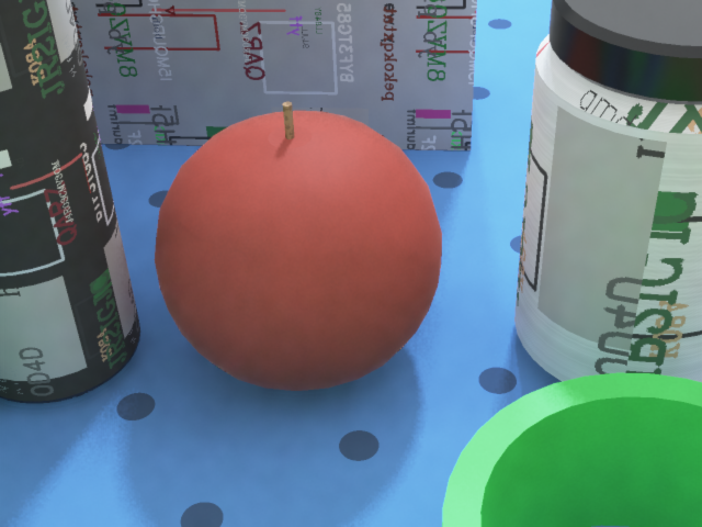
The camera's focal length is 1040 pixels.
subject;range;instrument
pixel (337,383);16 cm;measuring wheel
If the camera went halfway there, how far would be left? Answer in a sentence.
That comes to 8 cm.
